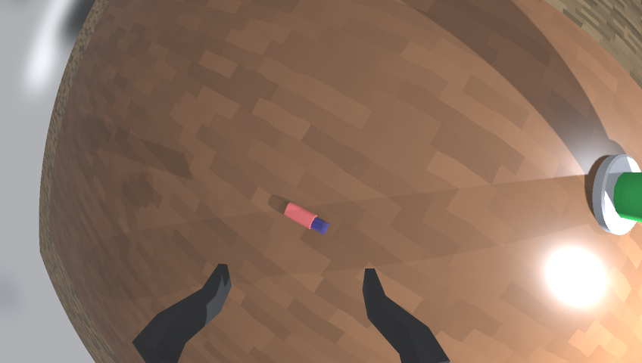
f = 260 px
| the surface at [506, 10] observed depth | 19.9 cm |
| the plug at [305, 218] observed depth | 26.1 cm |
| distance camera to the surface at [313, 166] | 27 cm |
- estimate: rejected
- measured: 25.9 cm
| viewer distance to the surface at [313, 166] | 25.9 cm |
